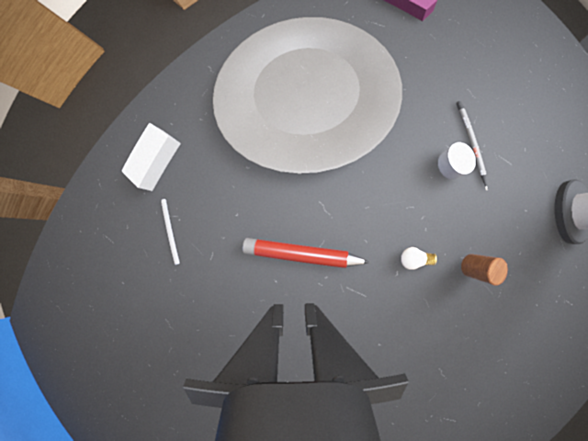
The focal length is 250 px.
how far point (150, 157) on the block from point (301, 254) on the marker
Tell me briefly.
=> Around 209 mm.
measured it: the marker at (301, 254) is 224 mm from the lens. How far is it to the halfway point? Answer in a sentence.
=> That comes to 112 mm.
